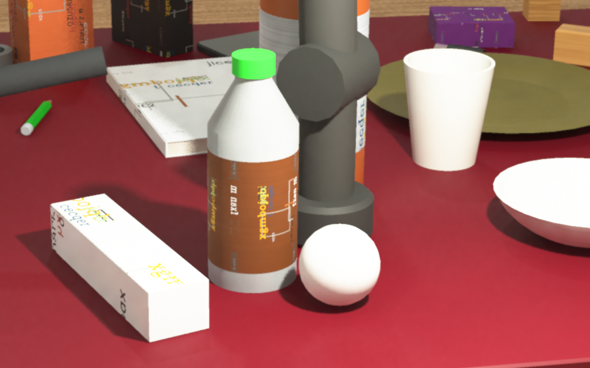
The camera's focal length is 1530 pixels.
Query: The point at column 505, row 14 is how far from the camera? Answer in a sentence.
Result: Seen from the camera, the point at column 505, row 14 lies at a depth of 169.5 centimetres.
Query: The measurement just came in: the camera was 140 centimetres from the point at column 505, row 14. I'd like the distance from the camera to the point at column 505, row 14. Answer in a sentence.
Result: The distance between the lens and the point at column 505, row 14 is 140 centimetres.
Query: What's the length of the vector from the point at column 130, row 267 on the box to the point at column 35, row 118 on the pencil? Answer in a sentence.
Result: The Euclidean distance from the point at column 130, row 267 on the box to the point at column 35, row 118 on the pencil measures 33.9 centimetres.
